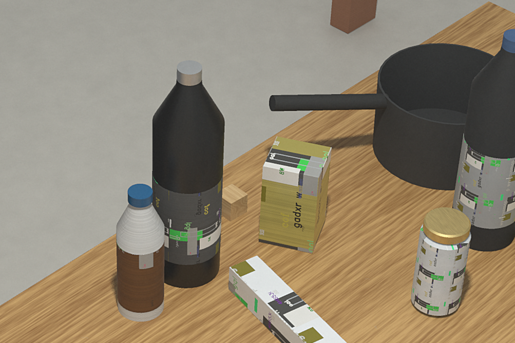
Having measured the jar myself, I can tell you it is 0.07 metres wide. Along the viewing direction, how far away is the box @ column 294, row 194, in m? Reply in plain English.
Measured from the camera, the box @ column 294, row 194 is 2.3 metres away.
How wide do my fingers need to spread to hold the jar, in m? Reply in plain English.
Edge to edge, the jar spans 0.07 metres.
